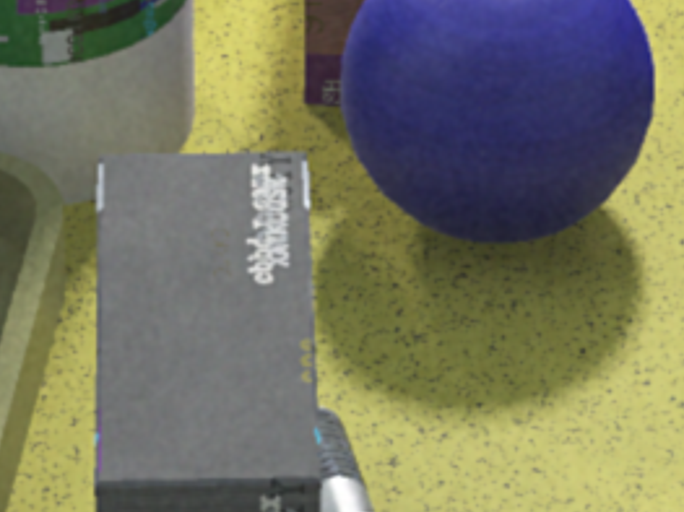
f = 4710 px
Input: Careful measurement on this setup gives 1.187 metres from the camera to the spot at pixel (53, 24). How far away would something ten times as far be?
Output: 11.87 metres
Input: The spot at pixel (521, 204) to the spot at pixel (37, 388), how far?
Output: about 0.128 metres
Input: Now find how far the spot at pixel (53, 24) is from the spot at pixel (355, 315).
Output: about 0.105 metres
